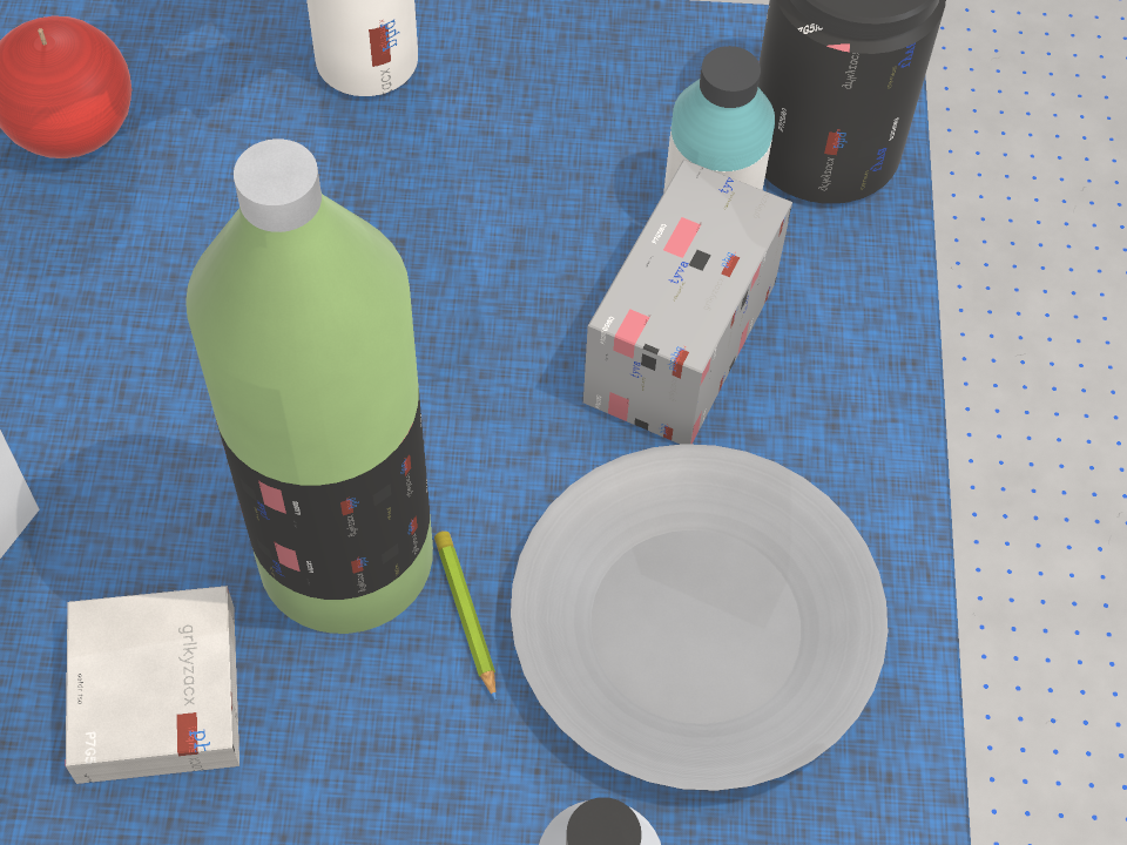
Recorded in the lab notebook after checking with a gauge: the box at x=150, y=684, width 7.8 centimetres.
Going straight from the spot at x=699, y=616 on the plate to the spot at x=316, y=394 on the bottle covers 27.9 centimetres.
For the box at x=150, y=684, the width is 7.8 centimetres.
